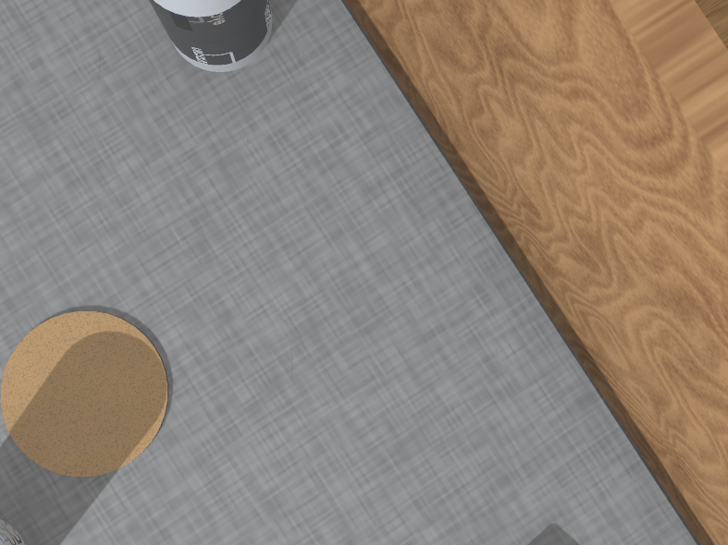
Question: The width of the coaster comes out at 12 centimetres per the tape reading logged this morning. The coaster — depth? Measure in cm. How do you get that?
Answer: True size ≈ 12.0 cm (as stated)
Edge pixels: (1, 393), (167, 393)
Size in the image = 167 - 1 = 166 px
Focal length ≈ 980 px
Depth = focal length · true size / size in the image = 980 · 12.0 / 166 = 70.8 cm
